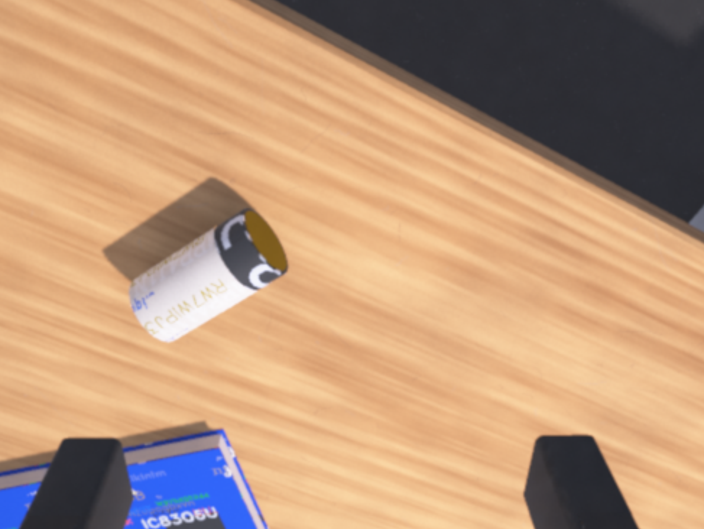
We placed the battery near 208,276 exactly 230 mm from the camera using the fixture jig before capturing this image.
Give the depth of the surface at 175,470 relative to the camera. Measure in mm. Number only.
297
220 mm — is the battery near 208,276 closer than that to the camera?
no
